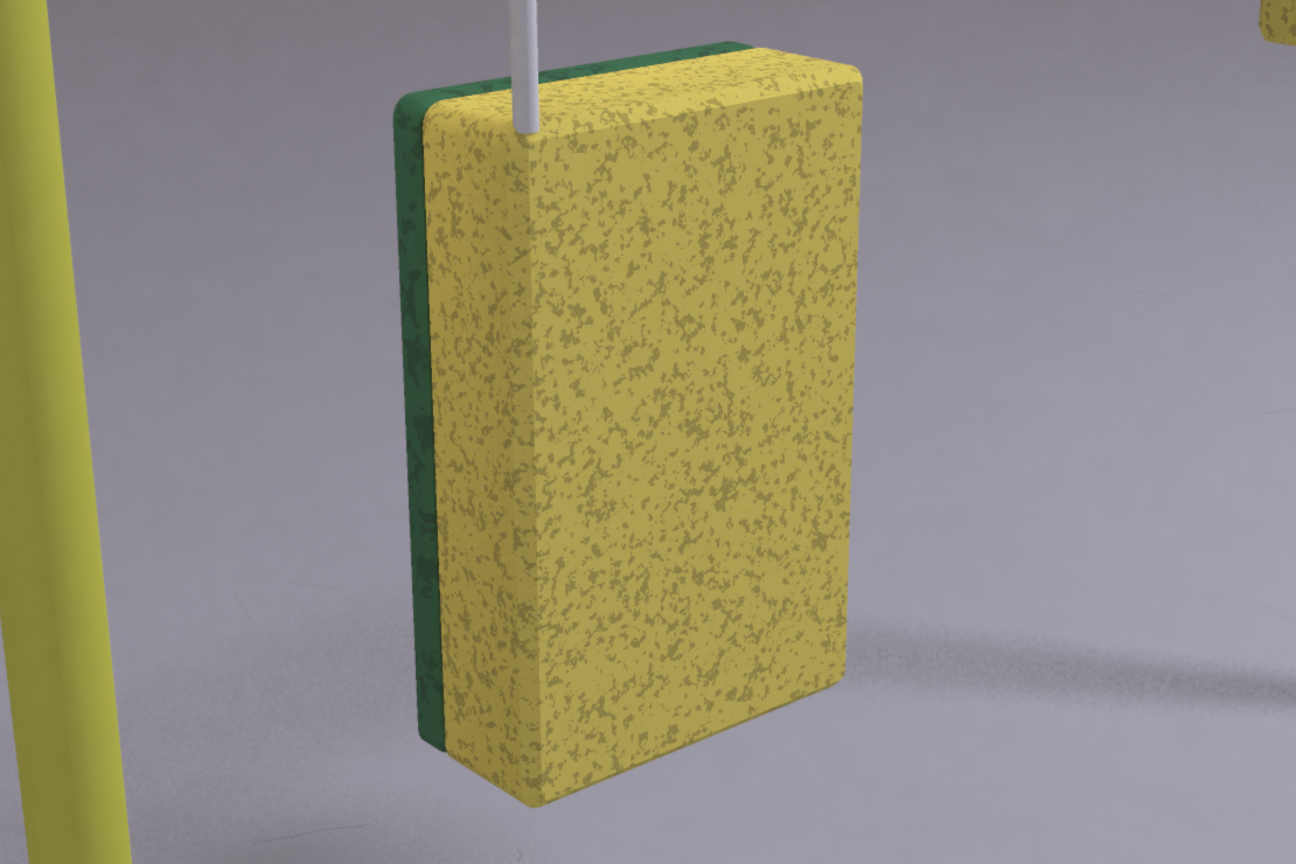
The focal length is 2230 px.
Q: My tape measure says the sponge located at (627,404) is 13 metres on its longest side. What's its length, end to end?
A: That 13 metres doesn't fit this picture. I'd estimate 0.101 metres.
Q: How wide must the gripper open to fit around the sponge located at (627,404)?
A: about 0.067 metres
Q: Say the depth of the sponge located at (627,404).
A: about 0.301 metres
